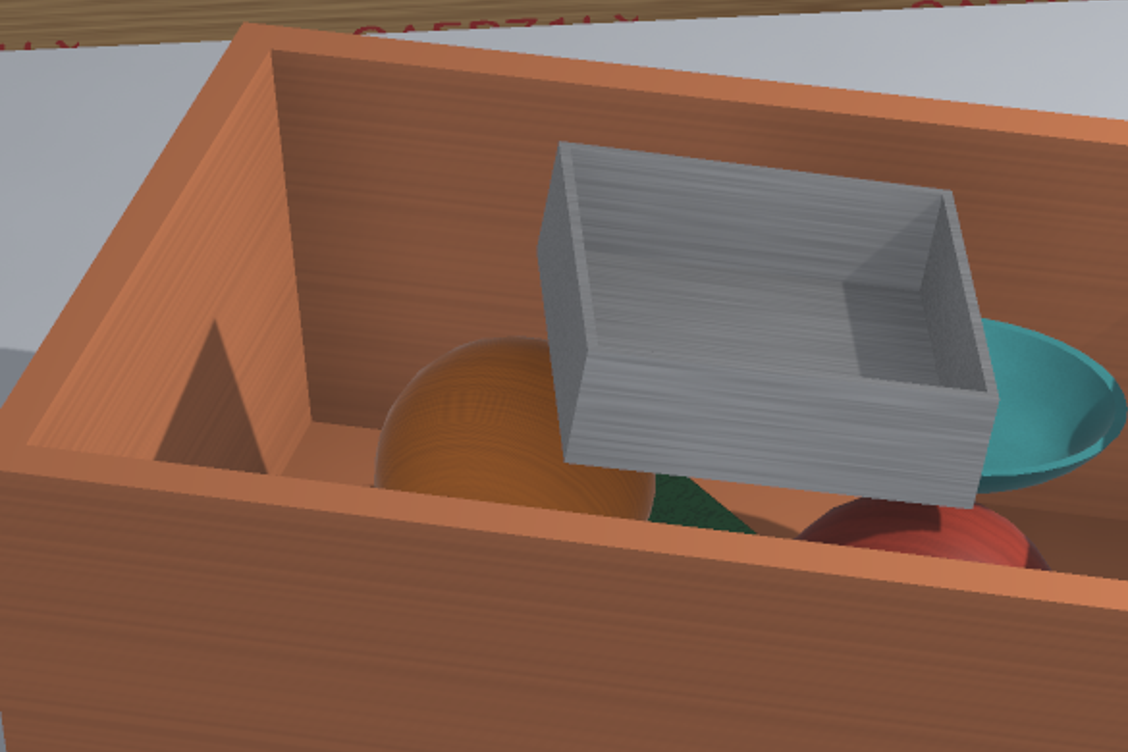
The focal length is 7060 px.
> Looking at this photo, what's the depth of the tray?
5.7 ft
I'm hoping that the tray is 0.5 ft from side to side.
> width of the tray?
0.4 ft
